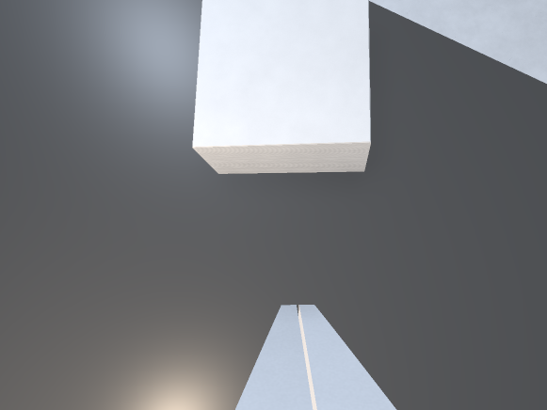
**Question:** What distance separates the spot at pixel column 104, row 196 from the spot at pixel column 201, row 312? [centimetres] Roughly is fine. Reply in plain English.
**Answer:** A string stretched from the spot at pixel column 104, row 196 to the spot at pixel column 201, row 312 would measure 19 cm.

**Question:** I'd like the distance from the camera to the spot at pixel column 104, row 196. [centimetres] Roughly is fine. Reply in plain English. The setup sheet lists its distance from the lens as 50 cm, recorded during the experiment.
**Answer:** The z-distance from the camera to the spot at pixel column 104, row 196 is 50 cm.

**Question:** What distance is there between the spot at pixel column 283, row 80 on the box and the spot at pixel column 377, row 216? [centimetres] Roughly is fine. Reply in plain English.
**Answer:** A string stretched from the spot at pixel column 283, row 80 on the box to the spot at pixel column 377, row 216 would measure 17 cm.

